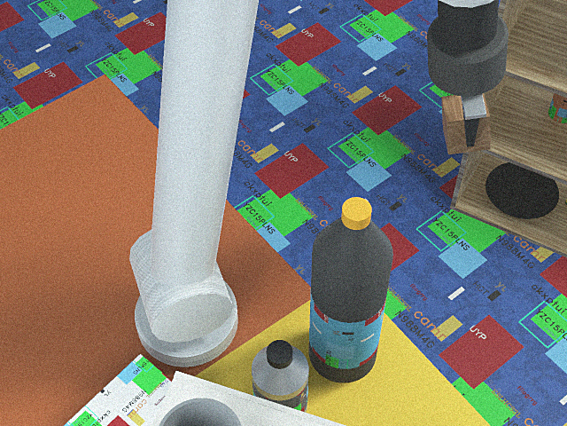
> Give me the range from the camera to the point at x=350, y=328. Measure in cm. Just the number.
100.1
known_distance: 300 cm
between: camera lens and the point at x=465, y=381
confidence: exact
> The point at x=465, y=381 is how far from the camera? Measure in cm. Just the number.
300
